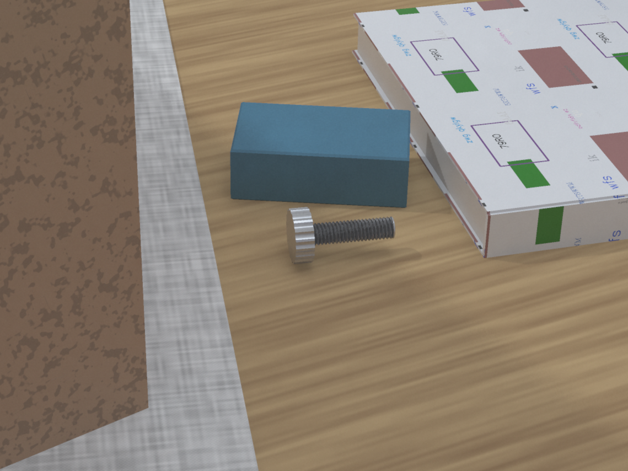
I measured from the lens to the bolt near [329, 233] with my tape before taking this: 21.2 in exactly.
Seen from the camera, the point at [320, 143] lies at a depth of 22.5 in.
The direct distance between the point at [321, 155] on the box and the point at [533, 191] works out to 3 in.
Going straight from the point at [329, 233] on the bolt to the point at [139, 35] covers 7.6 in.
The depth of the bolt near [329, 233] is 21.2 in.
